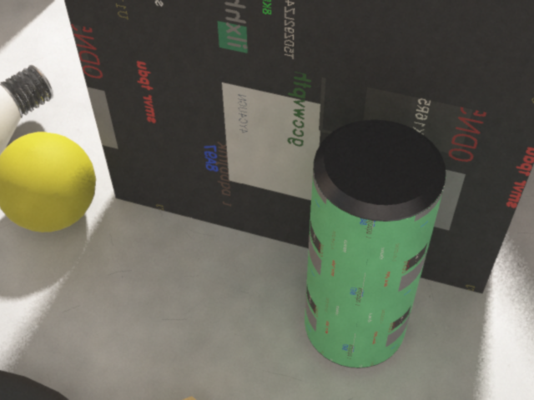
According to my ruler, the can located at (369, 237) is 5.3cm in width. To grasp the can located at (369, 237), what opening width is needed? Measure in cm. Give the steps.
True span = 5.3 cm (given)
There's nothing to calculate: the width is 5.3 cm.
